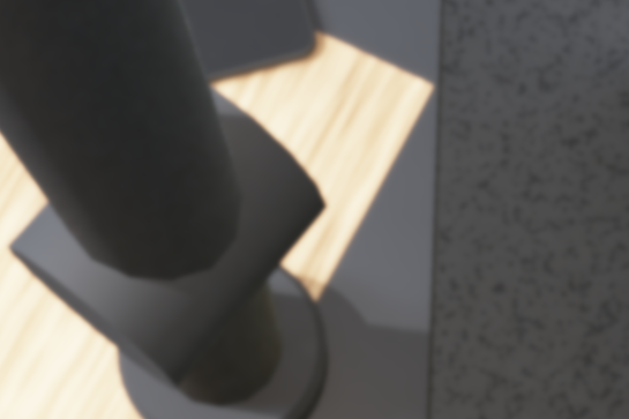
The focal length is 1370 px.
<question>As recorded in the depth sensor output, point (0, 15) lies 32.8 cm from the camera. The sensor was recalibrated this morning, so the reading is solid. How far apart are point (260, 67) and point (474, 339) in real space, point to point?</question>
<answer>Approx. 86.1 cm.</answer>
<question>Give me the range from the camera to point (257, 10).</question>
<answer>Approx. 85.5 cm.</answer>
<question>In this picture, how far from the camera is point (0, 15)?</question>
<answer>32.8 cm.</answer>
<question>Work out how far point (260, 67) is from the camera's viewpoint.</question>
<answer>Approx. 84.5 cm.</answer>
